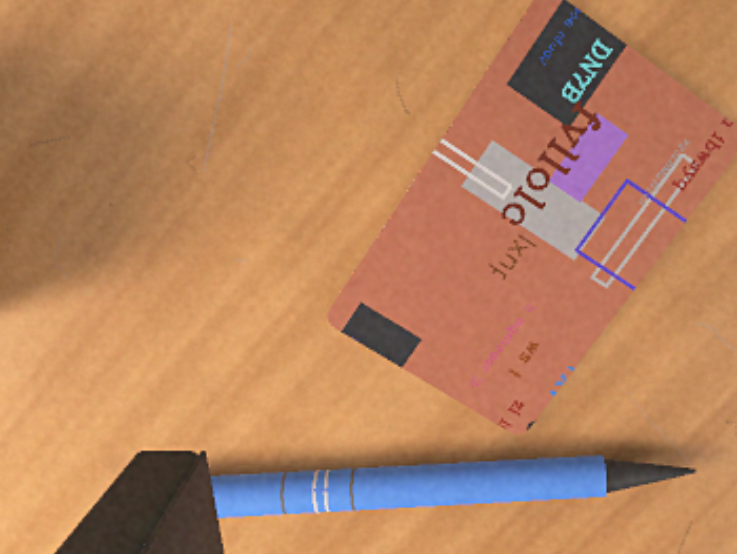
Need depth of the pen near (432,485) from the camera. Around 18.9 cm.
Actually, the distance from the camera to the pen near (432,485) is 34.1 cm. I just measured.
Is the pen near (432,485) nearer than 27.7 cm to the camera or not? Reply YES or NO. NO.
